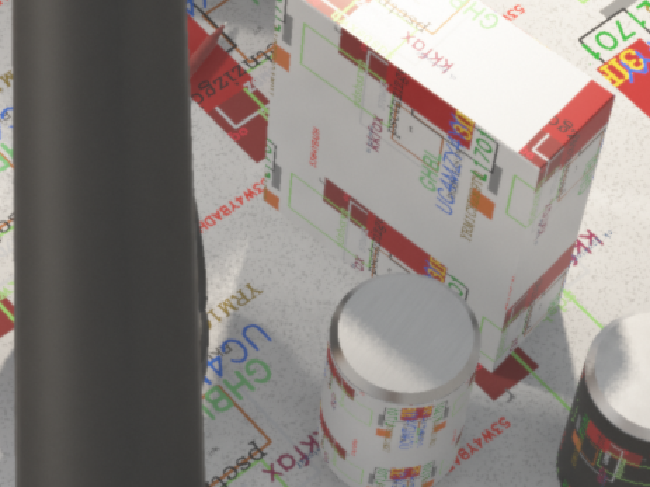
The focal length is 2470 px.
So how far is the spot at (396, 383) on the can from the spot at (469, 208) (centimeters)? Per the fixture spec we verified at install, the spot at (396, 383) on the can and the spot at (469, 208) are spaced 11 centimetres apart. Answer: 11 centimetres
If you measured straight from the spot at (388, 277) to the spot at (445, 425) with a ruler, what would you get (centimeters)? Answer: 8.8 centimetres
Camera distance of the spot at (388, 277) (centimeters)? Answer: 135.4 centimetres
